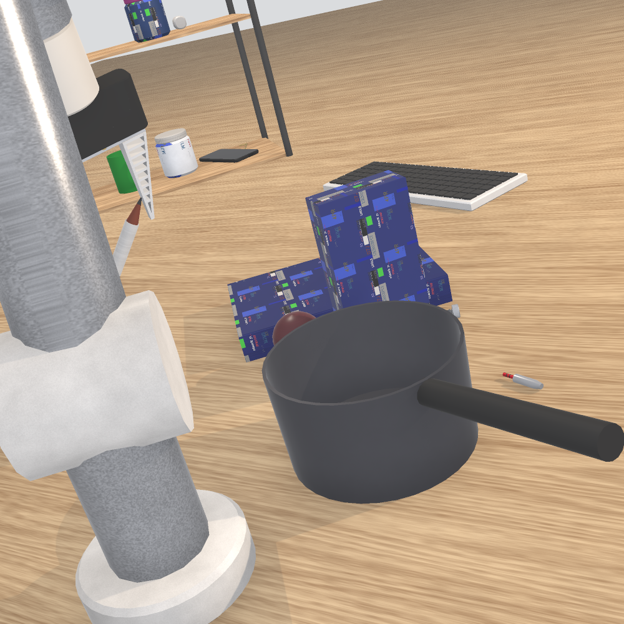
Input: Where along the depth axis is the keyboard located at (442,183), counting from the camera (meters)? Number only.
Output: 1.245
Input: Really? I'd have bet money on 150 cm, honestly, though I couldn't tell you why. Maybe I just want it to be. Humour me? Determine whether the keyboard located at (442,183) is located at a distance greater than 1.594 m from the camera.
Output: nope
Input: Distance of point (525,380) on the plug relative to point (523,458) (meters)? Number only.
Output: 0.104
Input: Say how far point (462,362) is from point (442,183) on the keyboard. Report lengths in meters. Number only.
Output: 0.687
